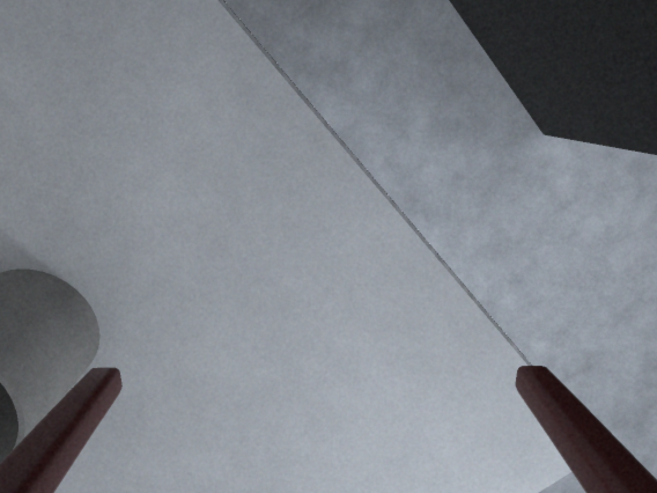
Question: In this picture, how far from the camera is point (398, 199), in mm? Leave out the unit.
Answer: 897

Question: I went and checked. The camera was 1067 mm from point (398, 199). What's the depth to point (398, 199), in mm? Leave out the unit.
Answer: 1067

